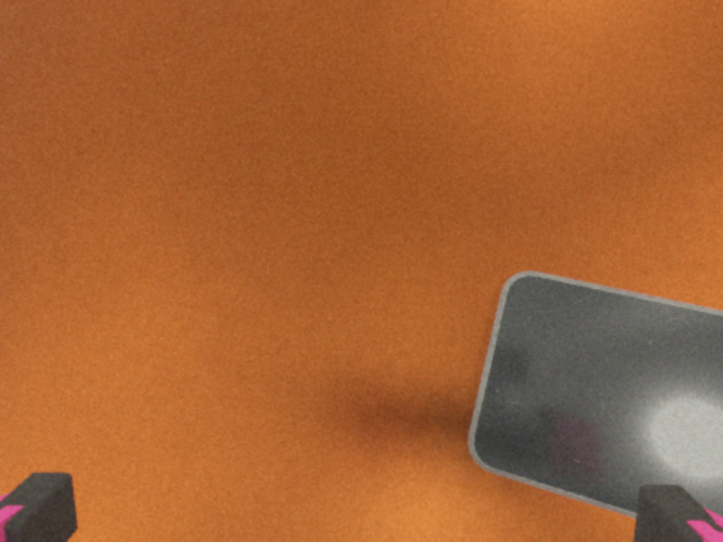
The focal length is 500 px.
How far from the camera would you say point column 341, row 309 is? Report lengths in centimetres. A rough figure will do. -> Around 20 centimetres.
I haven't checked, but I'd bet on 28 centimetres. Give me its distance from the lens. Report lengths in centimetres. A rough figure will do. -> Around 20 centimetres.
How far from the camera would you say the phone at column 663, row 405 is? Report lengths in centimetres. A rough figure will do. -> Around 16 centimetres.
